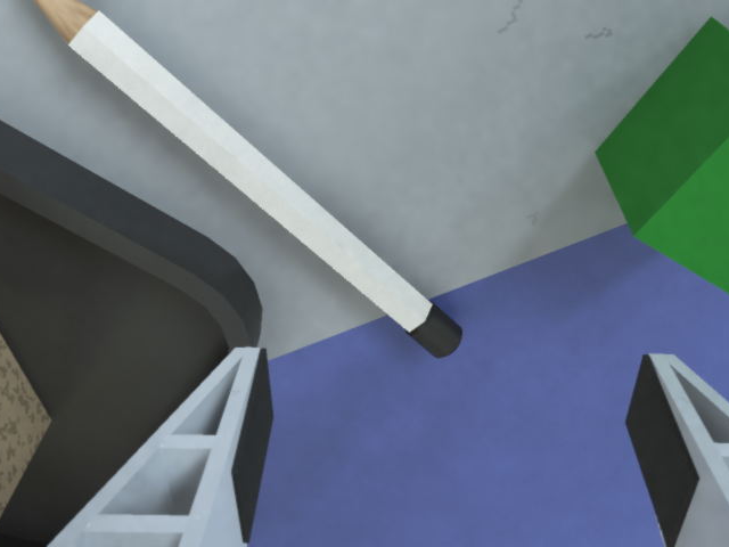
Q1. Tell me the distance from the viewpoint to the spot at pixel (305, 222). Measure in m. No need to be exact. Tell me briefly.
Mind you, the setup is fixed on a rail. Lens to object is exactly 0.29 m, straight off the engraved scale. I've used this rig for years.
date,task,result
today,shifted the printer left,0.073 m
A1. The stated value is 0.29 m.

